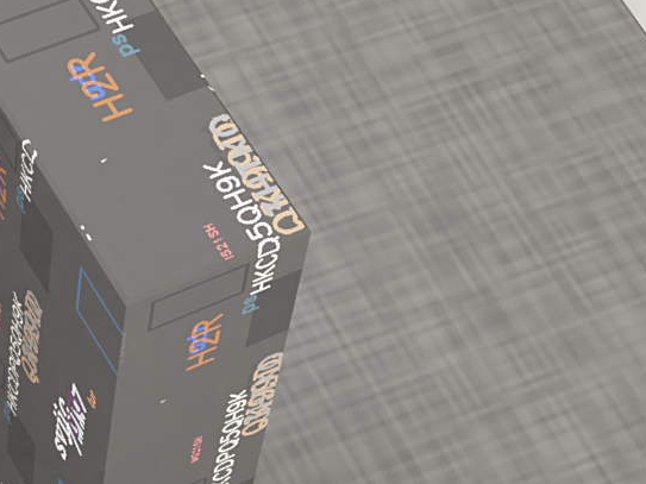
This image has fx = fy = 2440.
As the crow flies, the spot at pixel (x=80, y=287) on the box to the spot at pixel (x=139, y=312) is 0.019 m.
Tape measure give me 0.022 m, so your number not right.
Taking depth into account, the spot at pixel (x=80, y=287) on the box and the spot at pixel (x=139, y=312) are 0.022 m apart.
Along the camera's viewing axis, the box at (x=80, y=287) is 0.509 m out.
